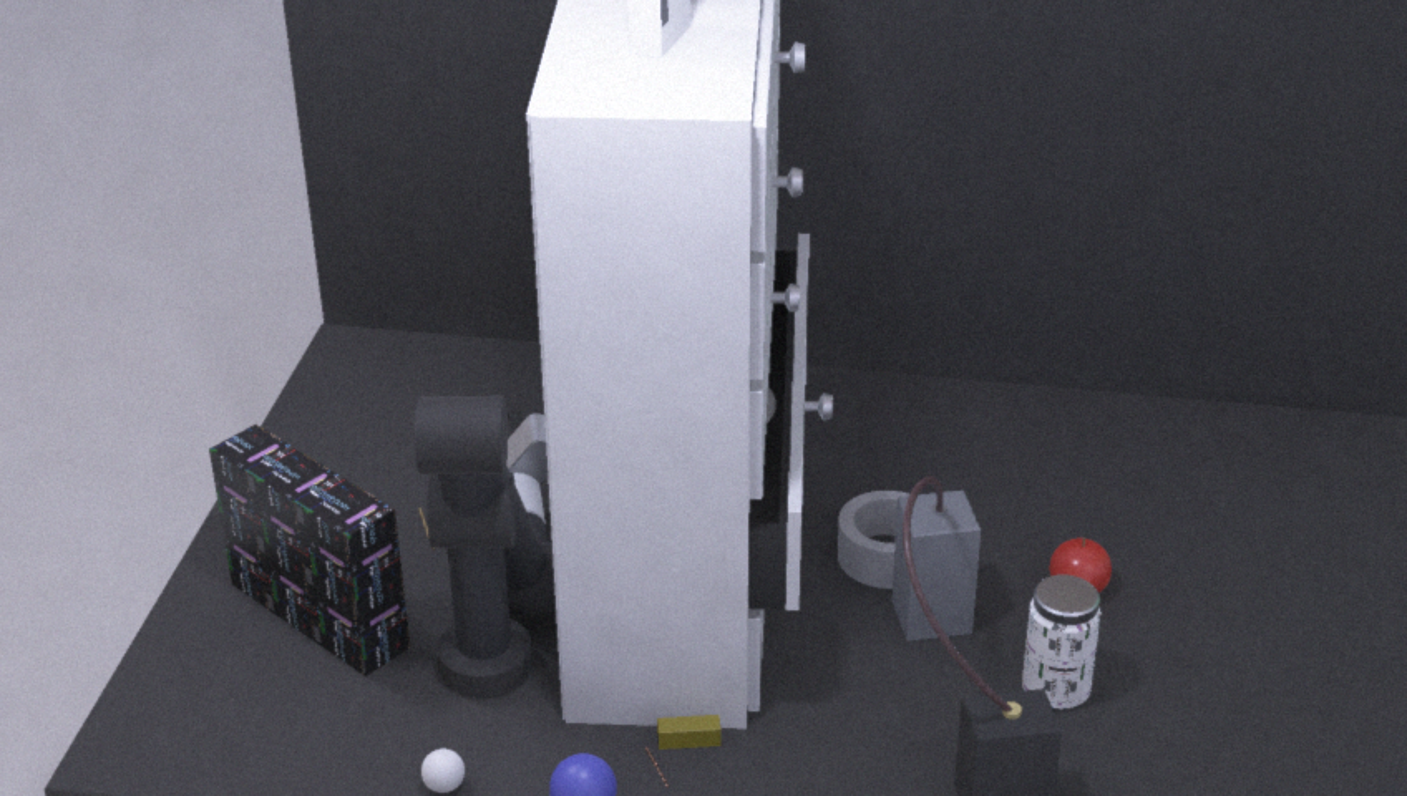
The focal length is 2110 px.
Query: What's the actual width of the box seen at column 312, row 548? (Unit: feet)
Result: 0.8 feet.
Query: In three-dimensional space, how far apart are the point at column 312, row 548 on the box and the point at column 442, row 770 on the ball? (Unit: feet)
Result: 0.9 feet.
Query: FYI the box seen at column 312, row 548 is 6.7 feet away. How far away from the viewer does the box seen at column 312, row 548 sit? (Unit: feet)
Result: 6.7 feet.
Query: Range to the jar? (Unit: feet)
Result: 6.5 feet.
